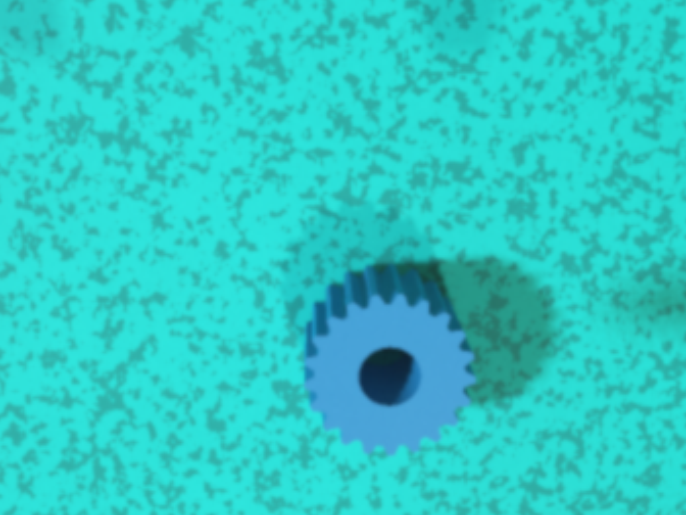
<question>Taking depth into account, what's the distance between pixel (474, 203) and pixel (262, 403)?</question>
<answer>A string stretched from pixel (474, 203) to pixel (262, 403) would measure 5.2cm.</answer>
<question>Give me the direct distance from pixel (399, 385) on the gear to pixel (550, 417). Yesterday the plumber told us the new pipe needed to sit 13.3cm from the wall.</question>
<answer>Pixel (399, 385) on the gear and pixel (550, 417) are 3.2cm apart.</answer>
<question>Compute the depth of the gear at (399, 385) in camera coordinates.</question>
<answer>The camera is separated from the gear at (399, 385) by 17.4cm.</answer>
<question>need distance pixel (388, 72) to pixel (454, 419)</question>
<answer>Between pixel (388, 72) and pixel (454, 419), the distance is 5.8cm.</answer>
